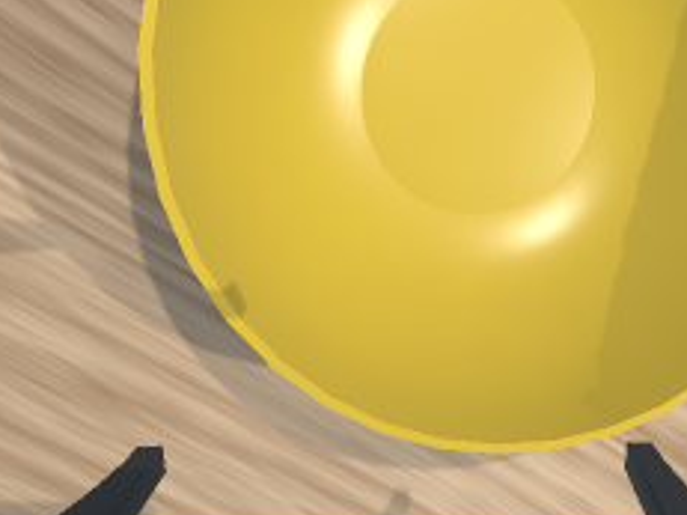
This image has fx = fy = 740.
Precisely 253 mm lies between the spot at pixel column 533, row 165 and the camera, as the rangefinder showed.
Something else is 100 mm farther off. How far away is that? 353 mm.
